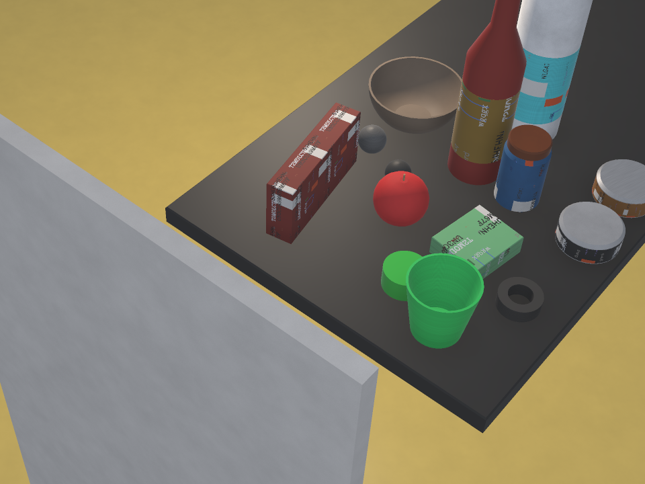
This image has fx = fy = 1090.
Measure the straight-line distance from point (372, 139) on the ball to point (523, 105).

~213mm

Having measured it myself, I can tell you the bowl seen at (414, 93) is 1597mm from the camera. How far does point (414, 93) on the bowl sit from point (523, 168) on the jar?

~268mm

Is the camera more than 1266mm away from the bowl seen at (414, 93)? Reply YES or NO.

YES

